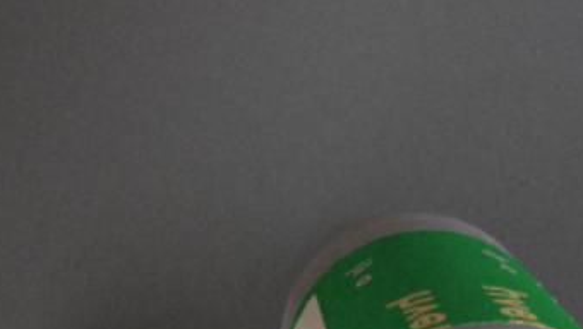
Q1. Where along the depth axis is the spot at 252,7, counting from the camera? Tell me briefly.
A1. Somewhere near 23.2 cm.

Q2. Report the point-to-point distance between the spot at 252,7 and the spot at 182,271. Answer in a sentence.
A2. I get 6.1 cm.

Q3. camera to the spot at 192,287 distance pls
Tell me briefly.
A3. Roughly 24.4 cm.

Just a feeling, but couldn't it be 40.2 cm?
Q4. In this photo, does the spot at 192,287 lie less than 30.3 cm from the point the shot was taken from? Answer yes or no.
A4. Yes.

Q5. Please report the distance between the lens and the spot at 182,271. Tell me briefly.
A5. Maybe 24.3 cm.

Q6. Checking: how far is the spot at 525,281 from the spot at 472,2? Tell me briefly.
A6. roughly 6.4 cm

